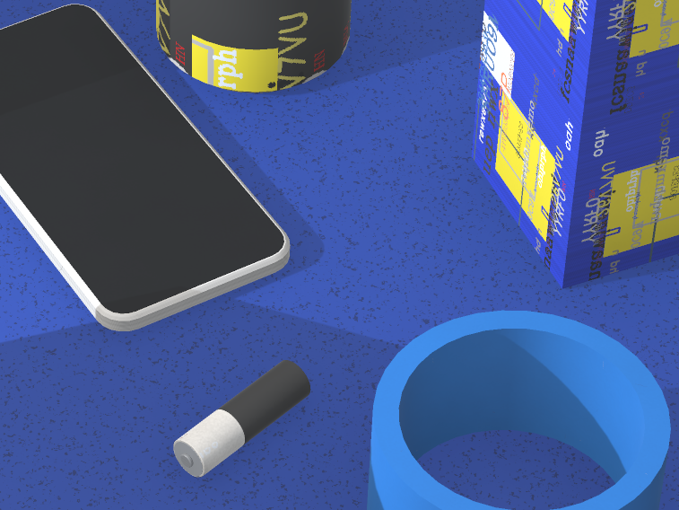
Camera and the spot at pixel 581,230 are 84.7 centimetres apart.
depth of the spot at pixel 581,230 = 84.7 centimetres
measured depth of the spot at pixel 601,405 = 80.4 centimetres
